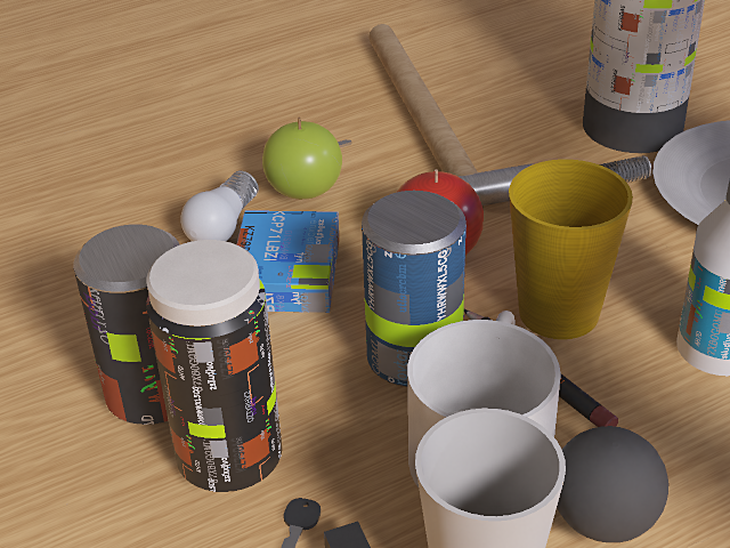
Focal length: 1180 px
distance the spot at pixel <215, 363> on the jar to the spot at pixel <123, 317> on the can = 88 mm.
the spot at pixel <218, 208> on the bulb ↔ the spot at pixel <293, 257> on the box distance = 78 mm.
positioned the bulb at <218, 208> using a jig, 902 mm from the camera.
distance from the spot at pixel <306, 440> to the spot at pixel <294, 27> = 575 mm.
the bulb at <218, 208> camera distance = 902 mm.
